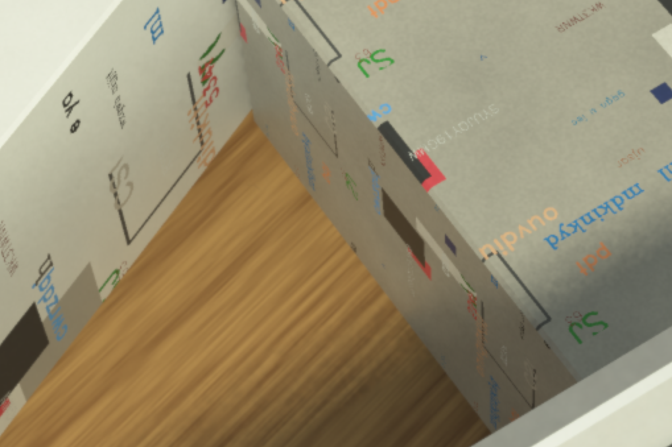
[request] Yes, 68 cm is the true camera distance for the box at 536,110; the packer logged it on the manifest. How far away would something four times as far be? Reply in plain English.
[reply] That would be 272 cm.
